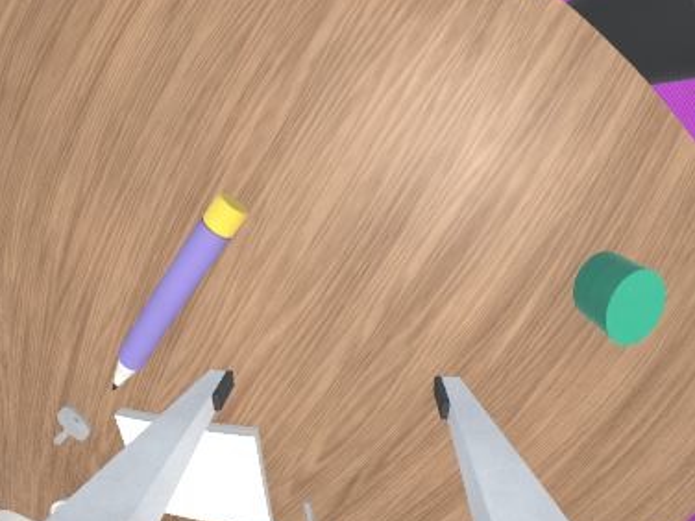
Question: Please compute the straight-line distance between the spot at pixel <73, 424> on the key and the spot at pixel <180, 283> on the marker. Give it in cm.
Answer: About 15.6cm

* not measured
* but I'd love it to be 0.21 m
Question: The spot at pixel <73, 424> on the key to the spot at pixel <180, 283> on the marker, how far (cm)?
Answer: About 15.6cm

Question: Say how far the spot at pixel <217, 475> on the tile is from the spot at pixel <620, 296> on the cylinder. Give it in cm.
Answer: About 22.7cm

